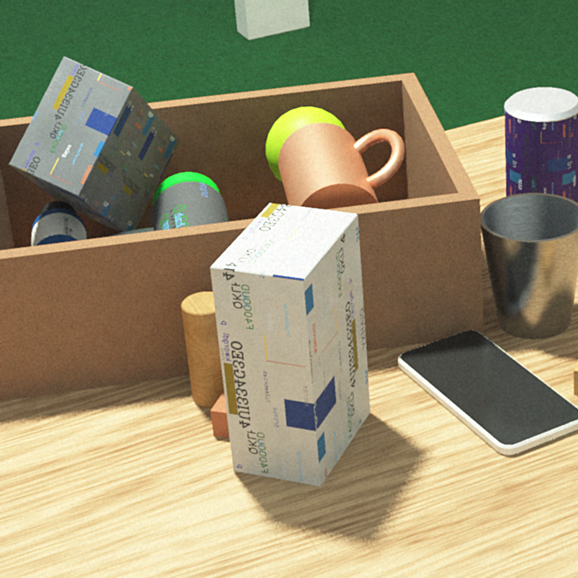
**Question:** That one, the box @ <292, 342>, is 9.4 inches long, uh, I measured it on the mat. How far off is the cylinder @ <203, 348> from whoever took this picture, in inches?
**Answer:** 60.6 inches

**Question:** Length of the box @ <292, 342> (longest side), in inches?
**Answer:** 9.4 inches

